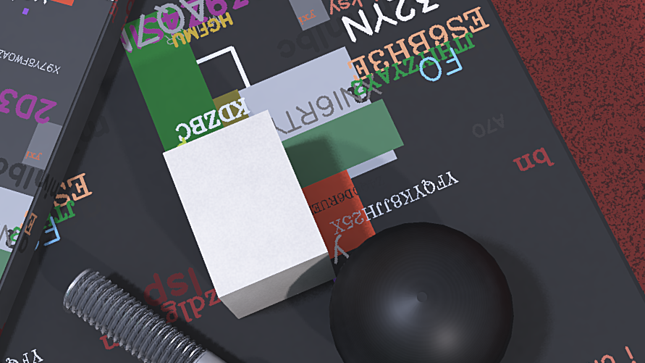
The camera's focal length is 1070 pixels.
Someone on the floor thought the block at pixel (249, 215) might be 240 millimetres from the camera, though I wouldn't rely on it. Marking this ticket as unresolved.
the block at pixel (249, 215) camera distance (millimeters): 333
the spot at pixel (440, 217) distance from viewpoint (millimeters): 370
